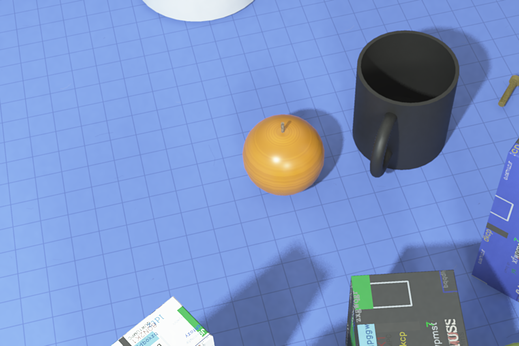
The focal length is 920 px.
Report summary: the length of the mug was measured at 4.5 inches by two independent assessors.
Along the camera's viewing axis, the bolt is 31.7 inches out.
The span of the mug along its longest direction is 4.5 inches.
